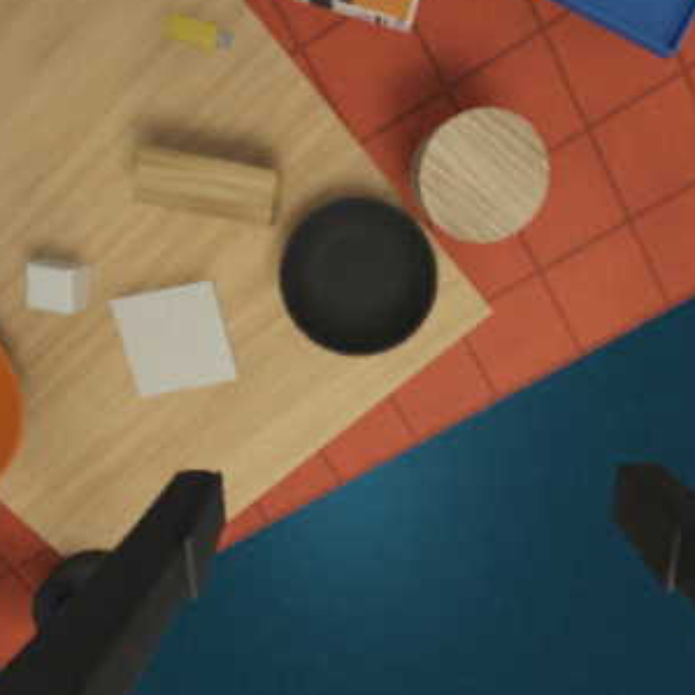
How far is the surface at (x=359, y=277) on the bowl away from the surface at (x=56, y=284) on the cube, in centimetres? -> approx. 17 centimeters
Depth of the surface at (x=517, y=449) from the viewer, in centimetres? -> approx. 126 centimeters
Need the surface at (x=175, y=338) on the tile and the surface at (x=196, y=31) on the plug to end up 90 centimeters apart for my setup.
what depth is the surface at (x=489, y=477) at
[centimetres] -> approx. 128 centimeters
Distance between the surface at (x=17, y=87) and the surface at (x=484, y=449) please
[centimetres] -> approx. 106 centimeters
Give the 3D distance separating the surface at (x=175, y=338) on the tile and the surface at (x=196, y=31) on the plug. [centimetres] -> approx. 17 centimeters
